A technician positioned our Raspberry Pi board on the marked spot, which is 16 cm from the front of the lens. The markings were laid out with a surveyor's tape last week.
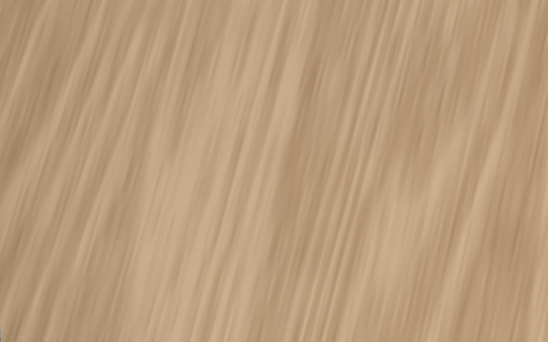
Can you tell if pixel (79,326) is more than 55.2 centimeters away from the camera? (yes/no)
yes
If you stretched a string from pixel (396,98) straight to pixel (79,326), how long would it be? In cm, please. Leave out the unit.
8.3
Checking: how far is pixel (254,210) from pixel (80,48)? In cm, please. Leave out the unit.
5.4
